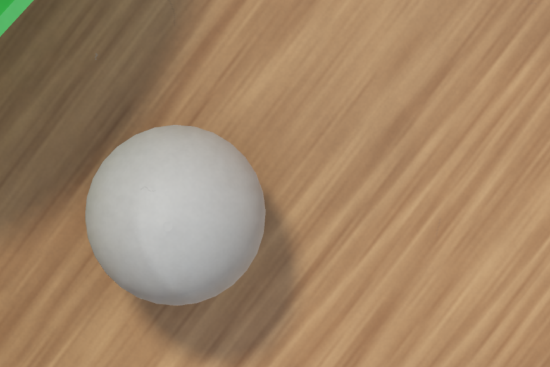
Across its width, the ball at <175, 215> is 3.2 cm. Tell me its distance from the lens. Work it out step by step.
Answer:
Physical size ≈ 3.2 cm (from the question)
Edges: (112, 278), (239, 151)
Apparent size = √((239 − 112)² + (278 − 151)²) = 180 px
Focal length ≈ 1380 px
Distance from the camera = focal length × physical size ÷ apparent size = 1380 × 3.2 ÷ 180 = 24.5 cm
